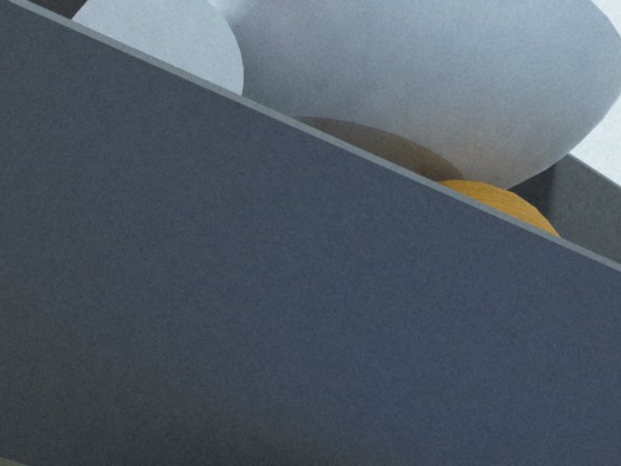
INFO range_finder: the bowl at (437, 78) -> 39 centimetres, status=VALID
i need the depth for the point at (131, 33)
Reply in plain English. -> That's 38.6 centimetres.
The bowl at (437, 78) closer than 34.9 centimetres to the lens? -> no
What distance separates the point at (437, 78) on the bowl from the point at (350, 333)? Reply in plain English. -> Straight line: 13.2 centimetres.
